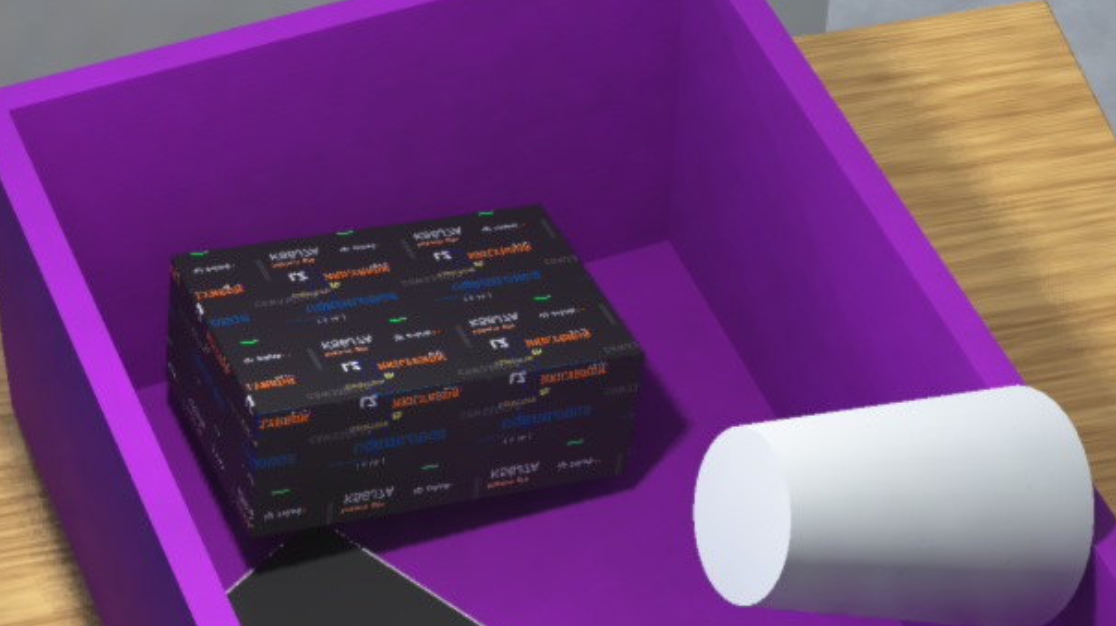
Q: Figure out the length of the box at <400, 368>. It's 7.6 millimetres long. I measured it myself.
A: I think there's been a mix-up: it looks like 179 millimetres, not 7.6 millimetres.
